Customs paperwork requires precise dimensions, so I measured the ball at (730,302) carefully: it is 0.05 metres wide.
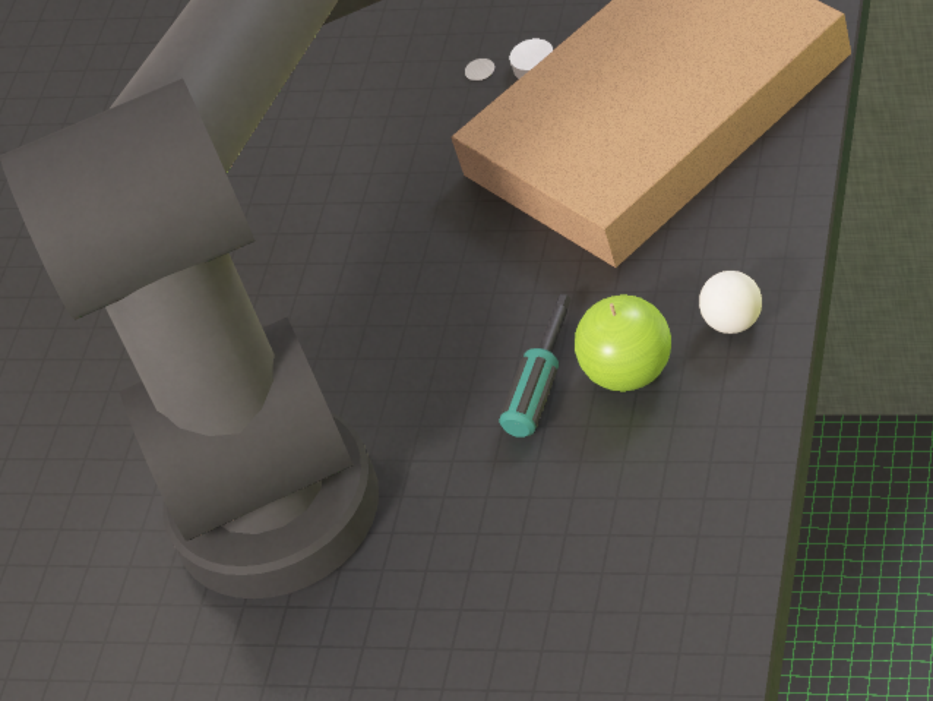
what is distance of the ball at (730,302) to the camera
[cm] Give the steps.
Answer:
Physical size = 5.0 cm (from the question)
Endpoints: (699, 302), (761, 302)
Size in pixels = 761 - 699 = 62 px
Focal length ≈ 2700 px
Distance = focal length × physical size / size in pixels = 2700 × 5.0 / 62 = 217.7 cm
